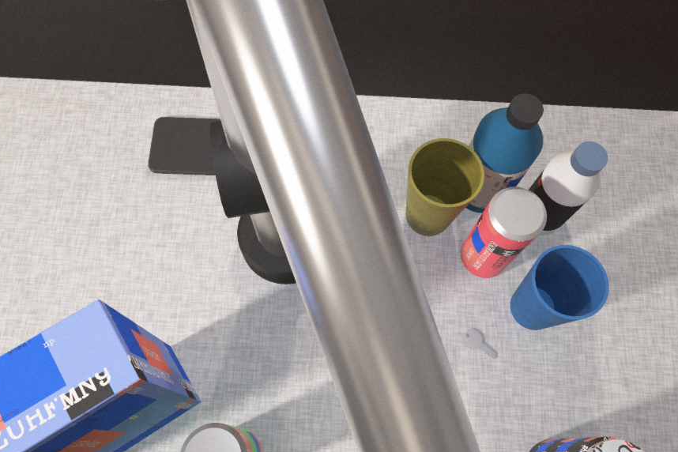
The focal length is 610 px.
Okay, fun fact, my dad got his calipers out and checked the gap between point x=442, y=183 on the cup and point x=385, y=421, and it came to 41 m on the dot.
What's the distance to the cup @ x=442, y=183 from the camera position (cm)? Roughly 66.4 centimeters.
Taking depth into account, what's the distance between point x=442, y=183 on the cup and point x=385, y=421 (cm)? That 41 m doesn't fit this picture. I'd estimate 41.2 centimeters.
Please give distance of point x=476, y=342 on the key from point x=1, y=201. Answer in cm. Roughly 54.9 centimeters.
